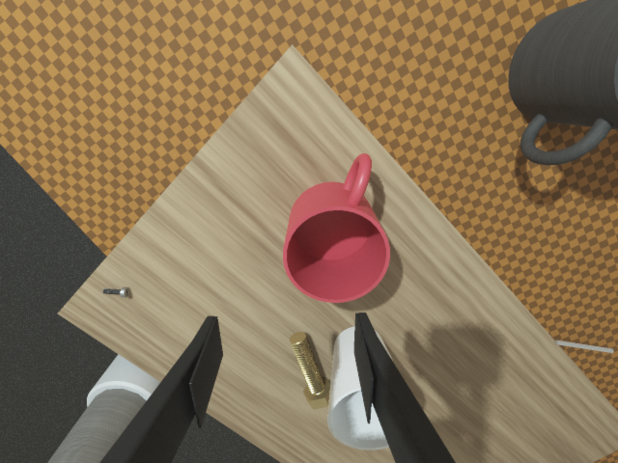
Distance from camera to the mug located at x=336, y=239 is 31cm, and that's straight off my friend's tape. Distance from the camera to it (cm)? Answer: 31cm
